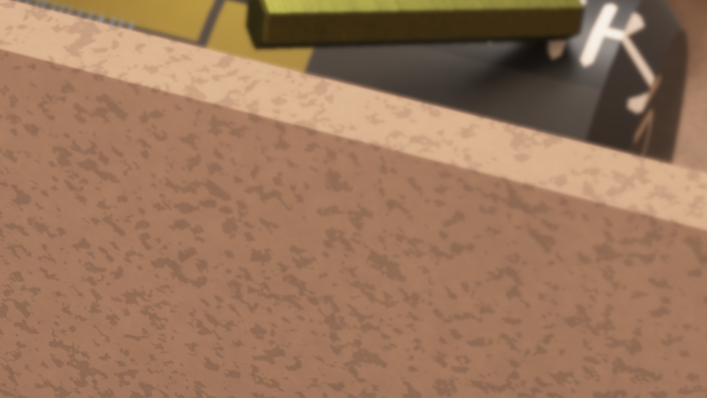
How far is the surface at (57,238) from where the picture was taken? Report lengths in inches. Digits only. 6.3
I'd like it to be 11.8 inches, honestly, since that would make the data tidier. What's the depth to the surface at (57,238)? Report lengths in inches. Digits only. 6.3
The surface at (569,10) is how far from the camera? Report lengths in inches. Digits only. 10.7
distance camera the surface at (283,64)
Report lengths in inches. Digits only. 11.1
